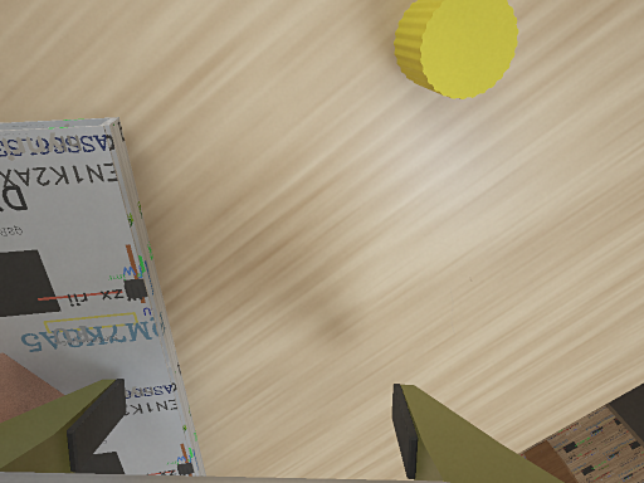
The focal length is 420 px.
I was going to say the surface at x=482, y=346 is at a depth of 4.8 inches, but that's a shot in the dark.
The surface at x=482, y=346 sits 6.3 inches from the camera.
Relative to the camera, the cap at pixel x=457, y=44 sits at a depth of 3.5 inches.
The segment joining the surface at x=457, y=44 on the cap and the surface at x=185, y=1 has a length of 2.4 inches.
